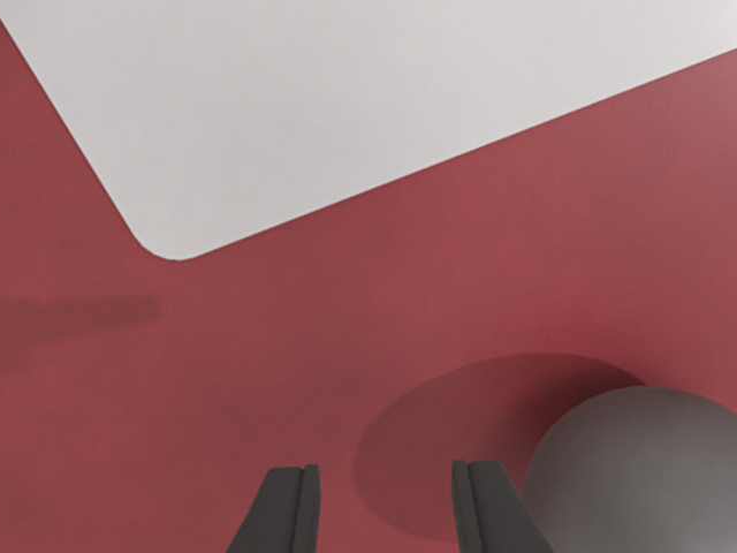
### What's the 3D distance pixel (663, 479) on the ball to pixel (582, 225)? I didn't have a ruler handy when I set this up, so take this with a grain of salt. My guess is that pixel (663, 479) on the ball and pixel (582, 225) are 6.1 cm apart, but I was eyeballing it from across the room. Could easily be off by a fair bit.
about 6.2 cm

